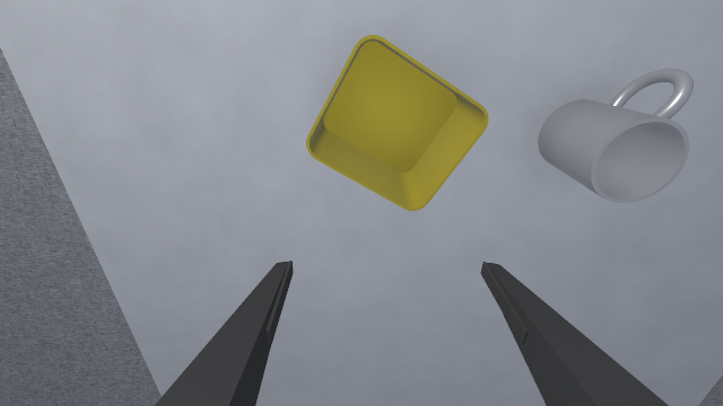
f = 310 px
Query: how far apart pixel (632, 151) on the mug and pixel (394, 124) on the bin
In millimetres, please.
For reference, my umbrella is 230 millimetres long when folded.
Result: A string stretched from pixel (632, 151) on the mug to pixel (394, 124) on the bin would measure 210 millimetres.
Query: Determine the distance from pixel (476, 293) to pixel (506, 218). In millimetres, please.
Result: Measured point to point, pixel (476, 293) and pixel (506, 218) are 112 millimetres apart.
